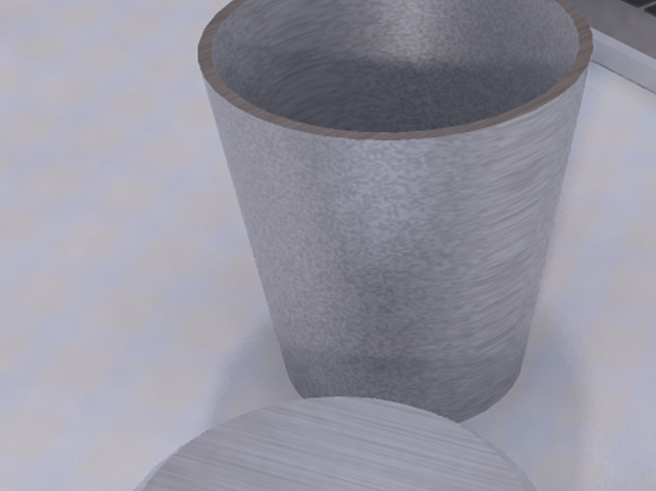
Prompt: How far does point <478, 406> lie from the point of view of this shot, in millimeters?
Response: 349 mm

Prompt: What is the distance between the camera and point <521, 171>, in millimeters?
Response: 303 mm

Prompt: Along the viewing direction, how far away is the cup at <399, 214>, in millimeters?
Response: 300 mm

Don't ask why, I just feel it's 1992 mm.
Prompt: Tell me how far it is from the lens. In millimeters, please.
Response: 300 mm

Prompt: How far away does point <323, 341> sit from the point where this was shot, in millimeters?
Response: 334 mm

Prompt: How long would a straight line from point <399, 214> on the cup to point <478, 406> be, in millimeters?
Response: 70 mm

